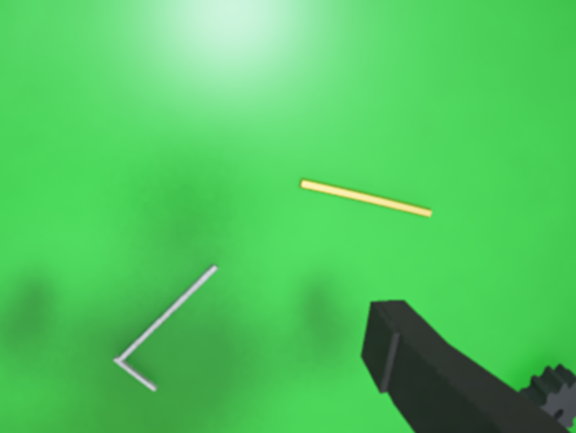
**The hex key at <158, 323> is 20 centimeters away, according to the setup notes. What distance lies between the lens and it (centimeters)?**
20

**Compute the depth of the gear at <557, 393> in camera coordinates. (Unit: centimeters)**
23.3

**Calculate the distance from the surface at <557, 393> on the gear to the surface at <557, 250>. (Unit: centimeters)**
8.7

